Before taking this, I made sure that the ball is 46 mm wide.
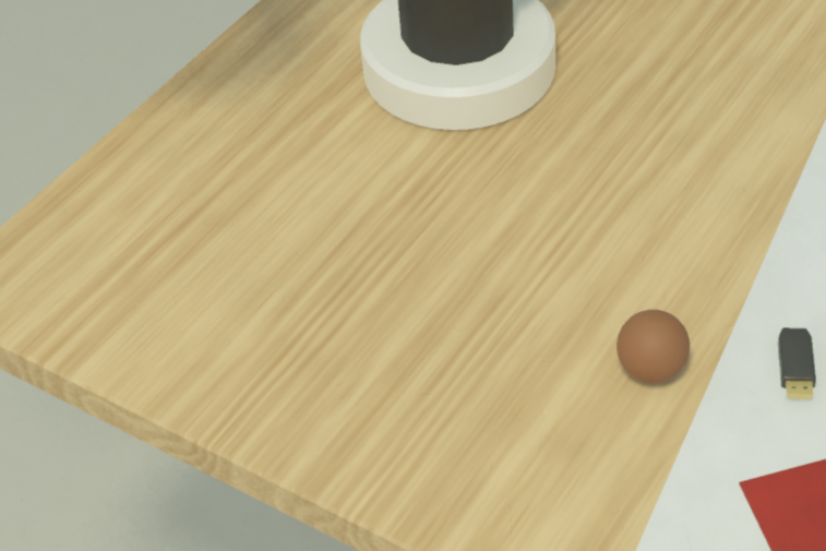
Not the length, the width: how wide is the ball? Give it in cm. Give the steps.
Real size: about 4.6 cm (given)
No estimate is needed, so the answer is 4.6 cm.
